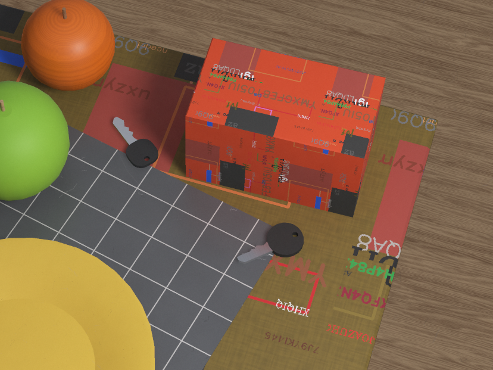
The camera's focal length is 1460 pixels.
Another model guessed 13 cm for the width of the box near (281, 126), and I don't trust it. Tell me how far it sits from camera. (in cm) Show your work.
Actual size ≈ 12.2 cm
Edges: (189, 103), (370, 147)
Size in the image = √((370 − 189)² + (147 − 103)²) = 186 px
Depth = focal length × actual size ÷ size in the image = 1460 × 12.2 ÷ 186 = 95.8 cm
